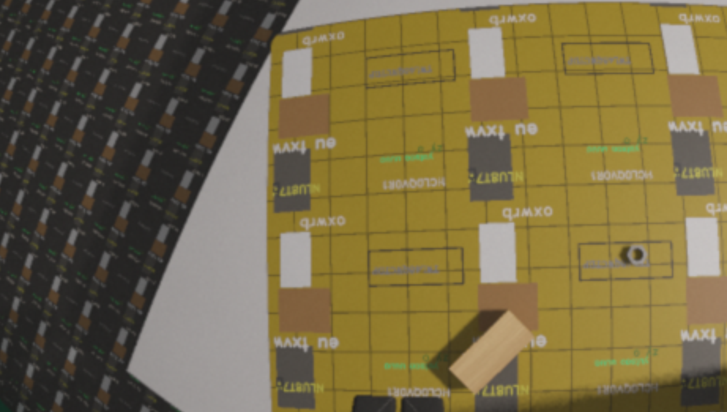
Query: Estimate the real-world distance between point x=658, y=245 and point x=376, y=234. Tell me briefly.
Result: Around 203 mm.
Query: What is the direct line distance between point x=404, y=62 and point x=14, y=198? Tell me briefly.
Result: Close to 1675 mm.
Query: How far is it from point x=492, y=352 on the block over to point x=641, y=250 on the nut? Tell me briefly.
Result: approx 125 mm
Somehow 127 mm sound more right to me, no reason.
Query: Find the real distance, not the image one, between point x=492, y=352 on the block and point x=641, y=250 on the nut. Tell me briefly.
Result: Around 125 mm, point to point.
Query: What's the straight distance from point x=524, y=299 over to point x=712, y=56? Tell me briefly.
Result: I'd say 239 mm.
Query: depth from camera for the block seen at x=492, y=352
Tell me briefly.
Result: Roughly 341 mm.
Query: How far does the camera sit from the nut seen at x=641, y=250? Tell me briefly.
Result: The nut seen at x=641, y=250 sits about 341 mm away.
